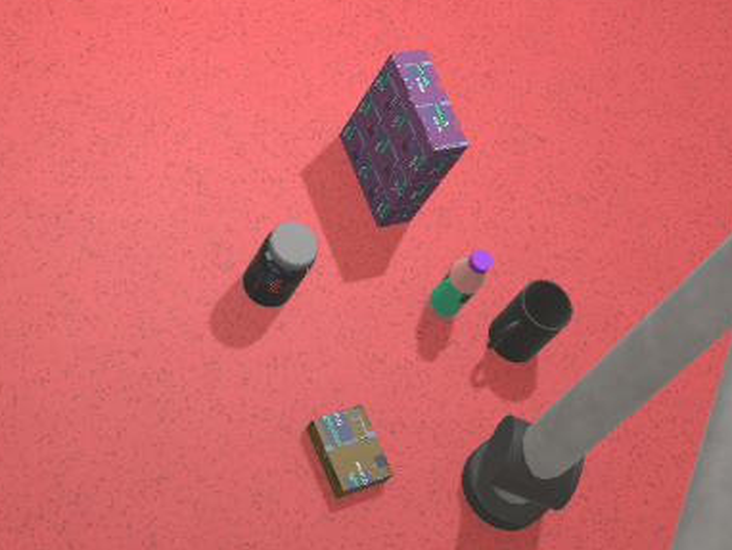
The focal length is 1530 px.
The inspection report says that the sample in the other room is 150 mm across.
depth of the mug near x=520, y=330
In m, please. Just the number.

2.04

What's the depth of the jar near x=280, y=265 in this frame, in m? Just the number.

1.91

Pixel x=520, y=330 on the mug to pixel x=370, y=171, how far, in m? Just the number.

0.3

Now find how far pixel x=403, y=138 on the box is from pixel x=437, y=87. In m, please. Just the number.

0.08

